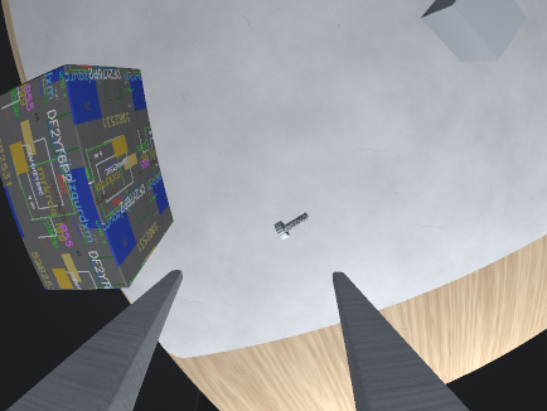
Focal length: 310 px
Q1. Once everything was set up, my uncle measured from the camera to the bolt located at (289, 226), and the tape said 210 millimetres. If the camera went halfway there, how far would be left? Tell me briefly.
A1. Going by the figure you gave, it's 105 millimetres.

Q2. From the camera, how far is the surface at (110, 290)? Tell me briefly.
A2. The camera is 1303 millimetres from the surface at (110, 290).

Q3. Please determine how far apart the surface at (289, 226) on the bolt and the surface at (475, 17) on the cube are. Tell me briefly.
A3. It comes to 178 millimetres.

